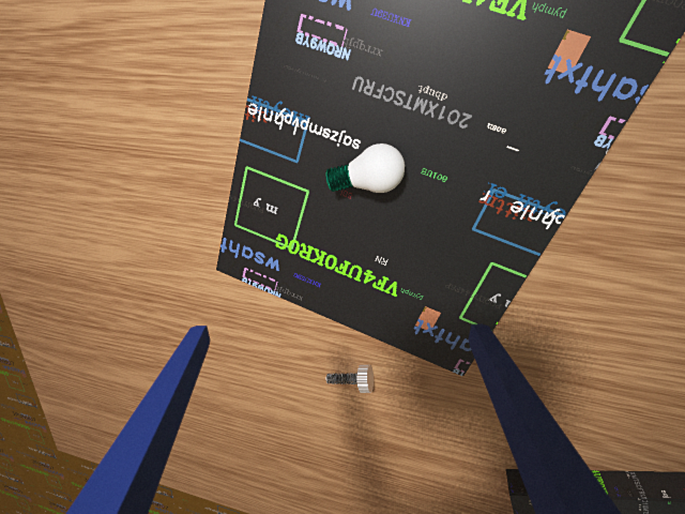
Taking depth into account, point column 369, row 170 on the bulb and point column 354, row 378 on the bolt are 158 millimetres apart.
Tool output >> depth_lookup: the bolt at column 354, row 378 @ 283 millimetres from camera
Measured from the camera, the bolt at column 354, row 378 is 283 millimetres away.
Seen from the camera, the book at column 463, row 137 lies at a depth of 188 millimetres.
